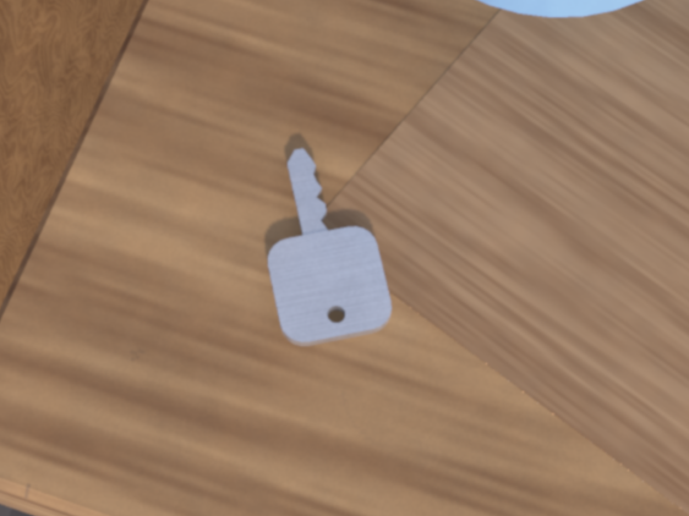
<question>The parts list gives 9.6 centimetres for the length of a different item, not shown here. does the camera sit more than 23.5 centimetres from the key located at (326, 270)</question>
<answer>yes</answer>
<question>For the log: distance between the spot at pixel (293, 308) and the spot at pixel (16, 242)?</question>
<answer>66.2 centimetres</answer>
